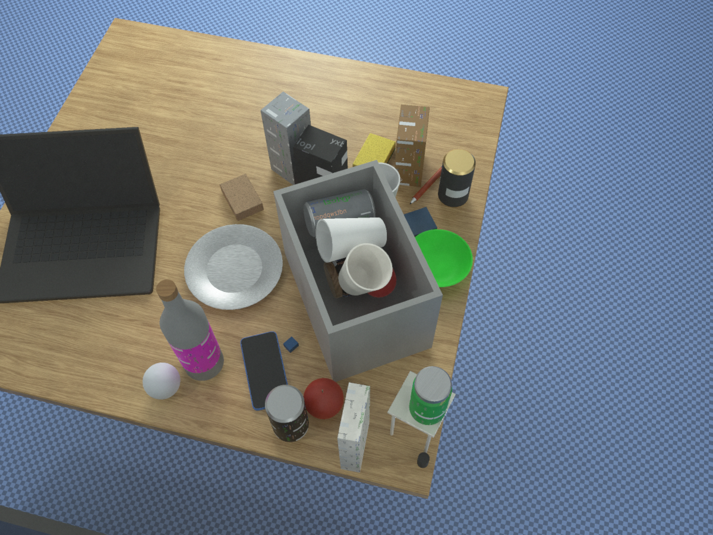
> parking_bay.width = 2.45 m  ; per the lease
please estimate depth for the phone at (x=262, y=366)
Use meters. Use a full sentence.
In camera coordinates, the phone at (x=262, y=366) has a depth of 1.35 m.
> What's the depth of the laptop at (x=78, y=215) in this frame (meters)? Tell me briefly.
The camera depth at the laptop at (x=78, y=215) is 1.51 m.
